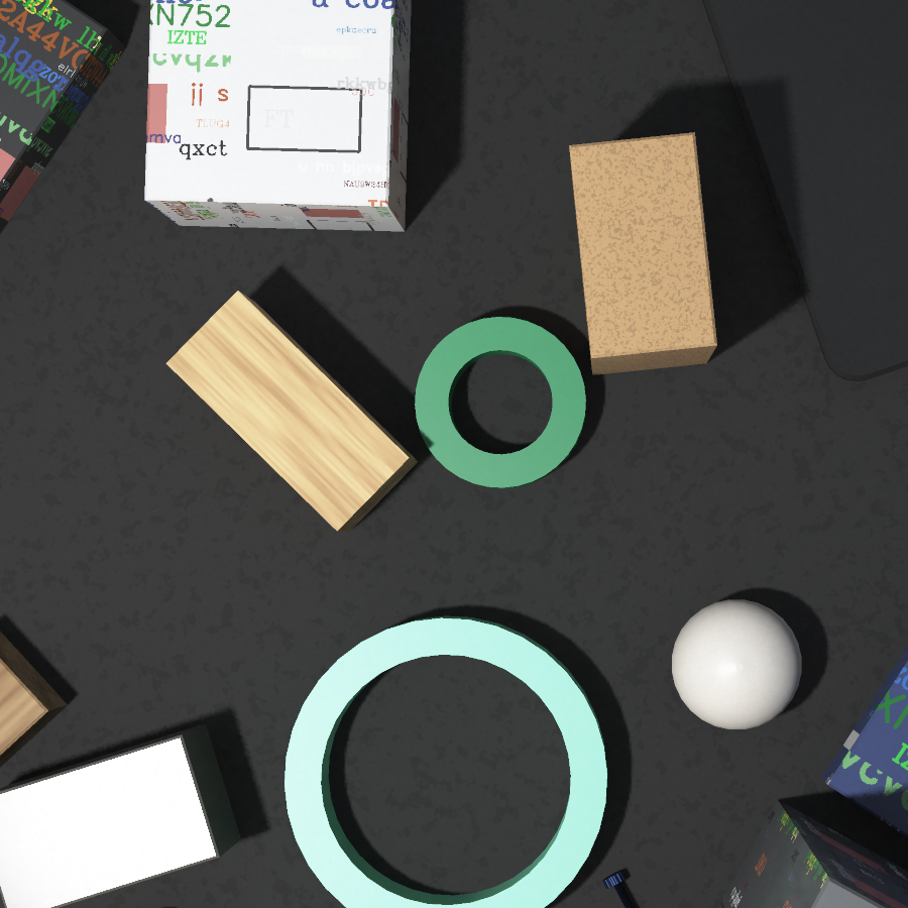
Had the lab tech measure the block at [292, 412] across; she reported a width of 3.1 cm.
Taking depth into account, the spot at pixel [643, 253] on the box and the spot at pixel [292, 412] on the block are 11.9 cm apart.
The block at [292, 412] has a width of 3.1 cm.
